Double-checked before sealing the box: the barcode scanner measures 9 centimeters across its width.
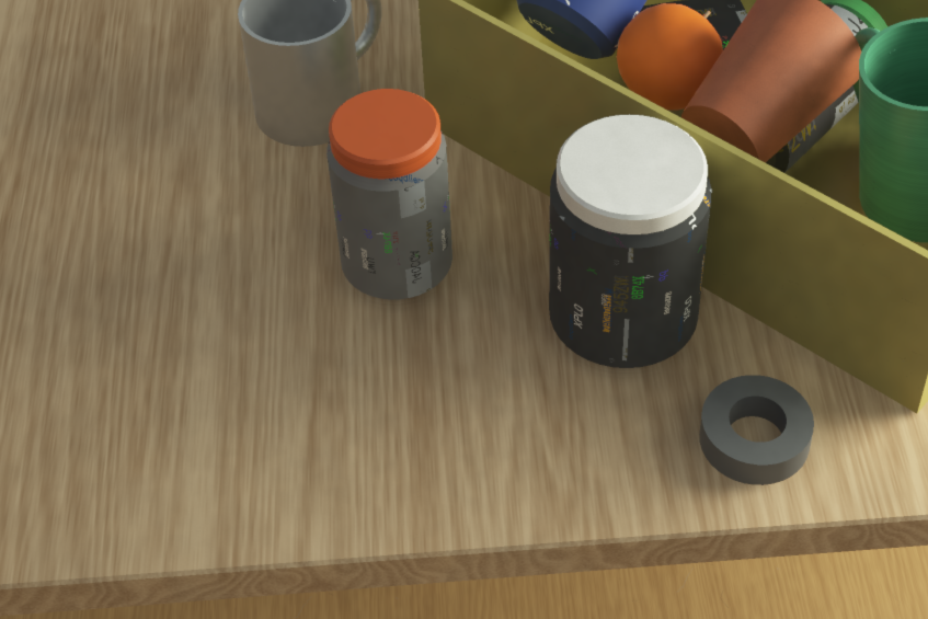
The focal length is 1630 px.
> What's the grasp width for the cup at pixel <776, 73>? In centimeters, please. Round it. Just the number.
7
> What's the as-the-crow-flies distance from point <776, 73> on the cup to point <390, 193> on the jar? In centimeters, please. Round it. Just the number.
23
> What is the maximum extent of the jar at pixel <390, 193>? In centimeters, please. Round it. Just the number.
13
